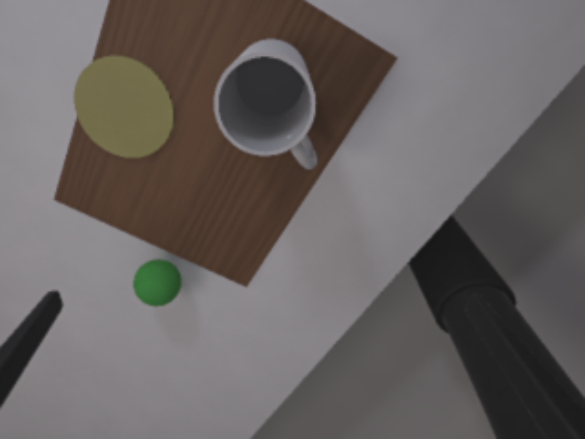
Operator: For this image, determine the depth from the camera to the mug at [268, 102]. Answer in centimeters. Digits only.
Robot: 36.4
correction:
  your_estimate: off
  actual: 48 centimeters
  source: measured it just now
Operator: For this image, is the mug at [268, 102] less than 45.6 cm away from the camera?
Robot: No.
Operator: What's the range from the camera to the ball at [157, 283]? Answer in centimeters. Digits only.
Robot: 54
